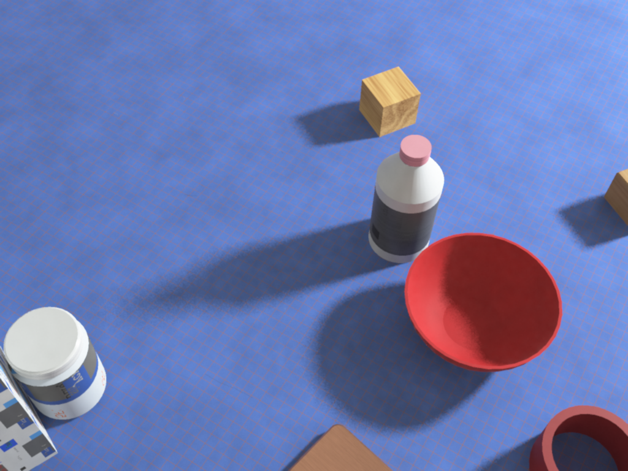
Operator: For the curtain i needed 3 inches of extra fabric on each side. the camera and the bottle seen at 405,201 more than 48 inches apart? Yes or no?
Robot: No
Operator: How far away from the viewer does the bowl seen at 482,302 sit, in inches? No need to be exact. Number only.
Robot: 33
